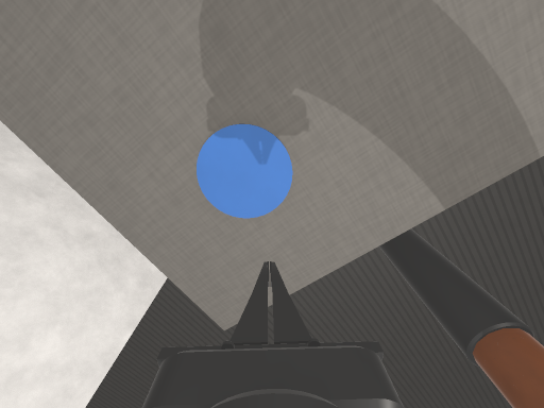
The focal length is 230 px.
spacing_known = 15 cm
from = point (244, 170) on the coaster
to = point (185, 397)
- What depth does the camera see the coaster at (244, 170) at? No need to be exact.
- ~19 cm.
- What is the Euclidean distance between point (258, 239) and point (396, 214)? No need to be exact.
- ~12 cm.
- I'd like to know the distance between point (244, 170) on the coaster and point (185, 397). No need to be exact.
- 15 cm.
